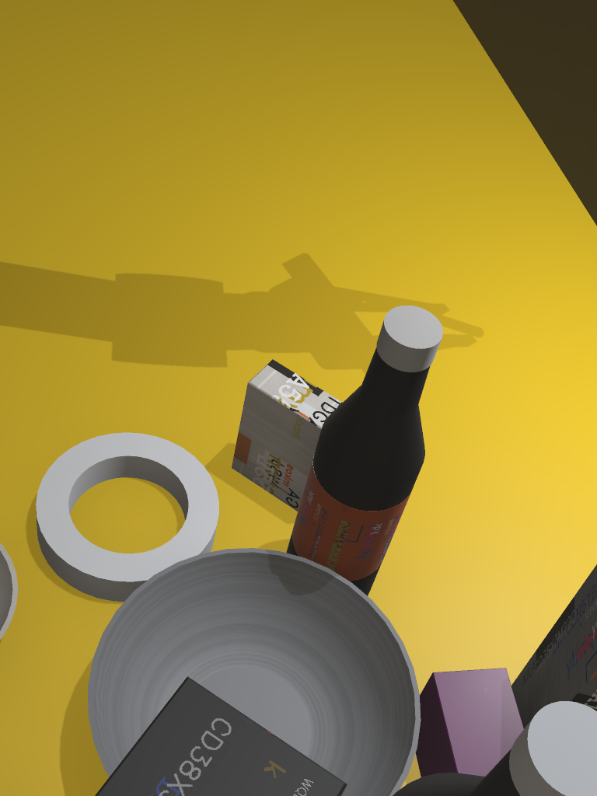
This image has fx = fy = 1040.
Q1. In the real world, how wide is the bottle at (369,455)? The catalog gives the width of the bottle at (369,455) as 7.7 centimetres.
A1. 7.7 centimetres.

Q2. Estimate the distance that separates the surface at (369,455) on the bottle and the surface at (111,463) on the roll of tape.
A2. ~28.1 centimetres.

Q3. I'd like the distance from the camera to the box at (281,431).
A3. ~88.1 centimetres.

